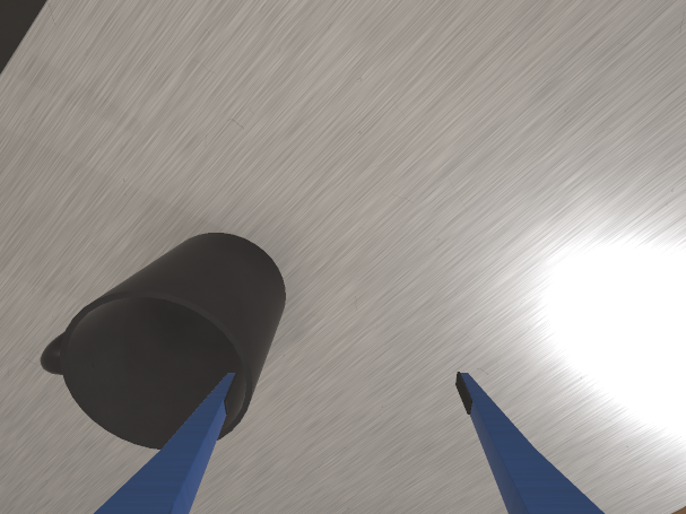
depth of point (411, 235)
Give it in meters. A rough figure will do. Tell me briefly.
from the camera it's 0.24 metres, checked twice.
It's 0.24 metres away.
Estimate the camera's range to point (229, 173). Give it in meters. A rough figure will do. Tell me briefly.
The depth is 0.23 metres.
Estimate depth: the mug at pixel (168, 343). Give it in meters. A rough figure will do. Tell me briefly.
Depth: 0.24 metres.
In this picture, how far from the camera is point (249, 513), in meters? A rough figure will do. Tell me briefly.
That's 0.33 metres.
